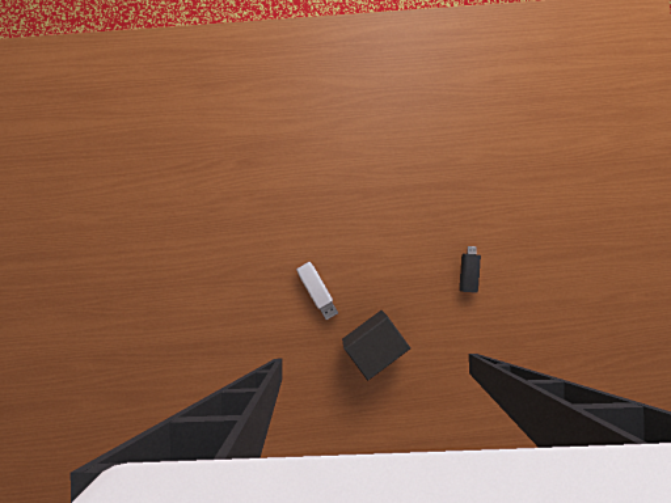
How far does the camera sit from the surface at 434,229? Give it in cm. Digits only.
25.1

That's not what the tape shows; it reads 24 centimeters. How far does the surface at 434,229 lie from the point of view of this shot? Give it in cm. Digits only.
24

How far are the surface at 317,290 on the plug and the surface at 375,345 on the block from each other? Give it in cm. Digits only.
6.1

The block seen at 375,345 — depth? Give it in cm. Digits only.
21.1

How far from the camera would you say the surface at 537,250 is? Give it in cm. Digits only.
24.3

